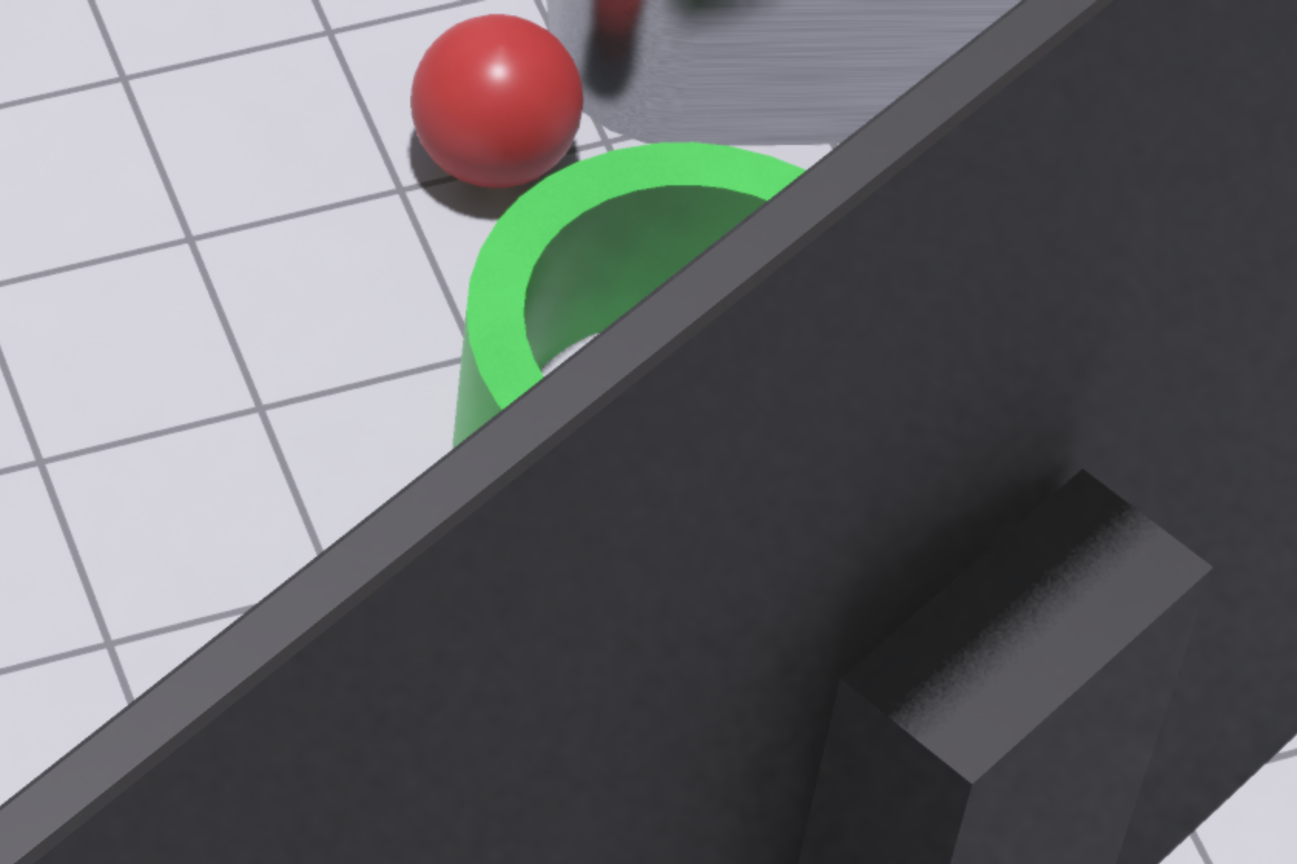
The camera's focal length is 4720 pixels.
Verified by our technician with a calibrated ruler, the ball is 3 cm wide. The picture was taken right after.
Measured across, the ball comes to 3 cm.
